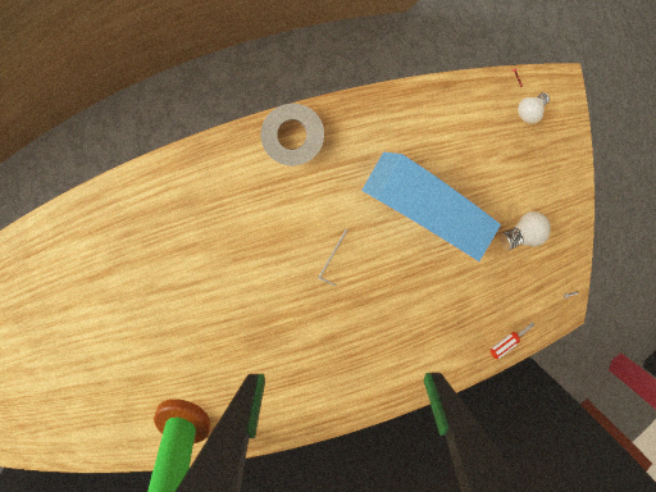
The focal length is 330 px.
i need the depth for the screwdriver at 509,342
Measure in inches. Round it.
18 in
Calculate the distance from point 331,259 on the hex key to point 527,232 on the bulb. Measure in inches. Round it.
10 in
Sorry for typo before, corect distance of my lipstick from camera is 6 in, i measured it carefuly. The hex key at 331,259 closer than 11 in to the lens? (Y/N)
N
